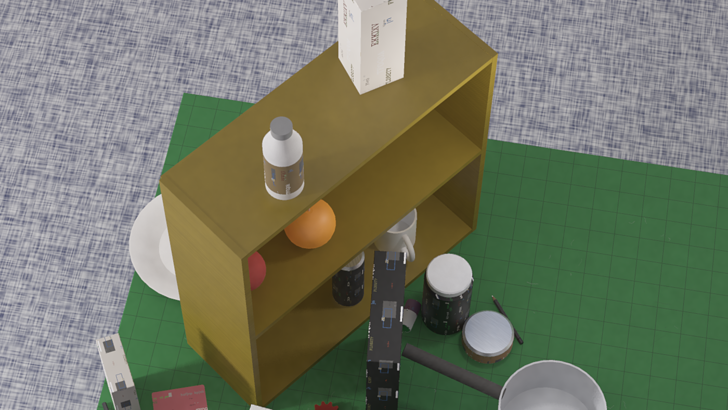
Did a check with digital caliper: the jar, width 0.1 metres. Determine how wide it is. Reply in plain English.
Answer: You said it's 0.1 metres.
